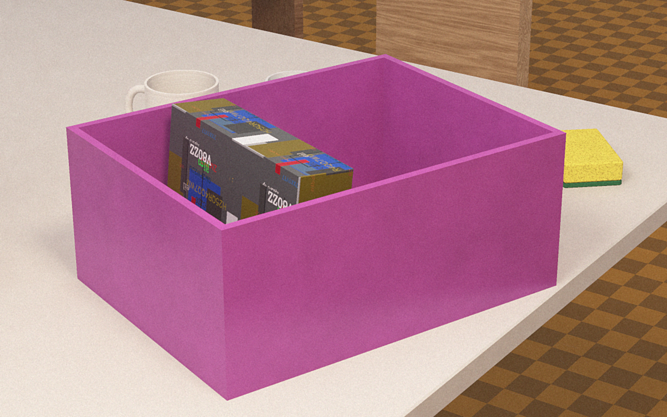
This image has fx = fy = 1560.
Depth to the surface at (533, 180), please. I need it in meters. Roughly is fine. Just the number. 1.5
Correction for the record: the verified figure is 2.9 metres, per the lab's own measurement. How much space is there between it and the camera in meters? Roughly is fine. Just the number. 2.9
